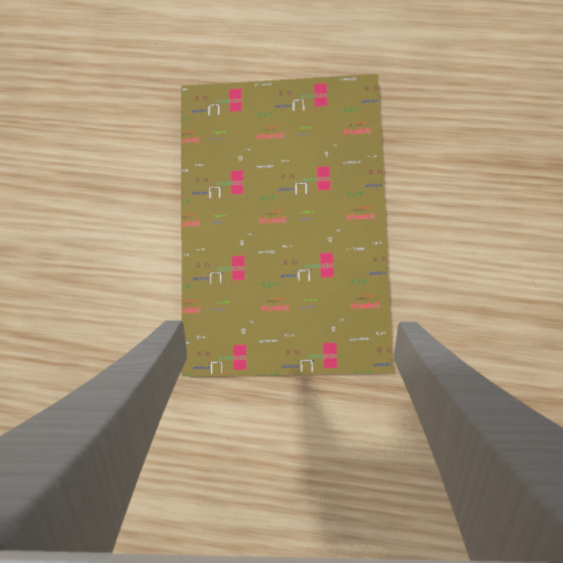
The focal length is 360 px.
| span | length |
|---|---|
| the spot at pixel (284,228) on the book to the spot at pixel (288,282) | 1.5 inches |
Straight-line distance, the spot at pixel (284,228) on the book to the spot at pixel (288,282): 1.5 inches.
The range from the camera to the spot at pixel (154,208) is 10.8 inches.
